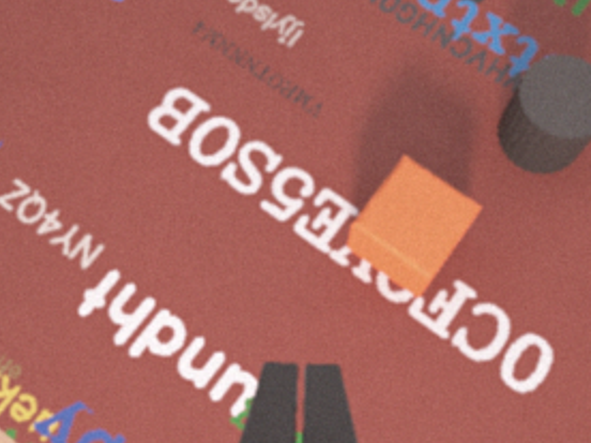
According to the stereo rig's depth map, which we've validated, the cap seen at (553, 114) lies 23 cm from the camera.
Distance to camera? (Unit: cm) That's 23 cm.
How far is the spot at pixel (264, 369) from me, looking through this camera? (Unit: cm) The depth is 11.6 cm.
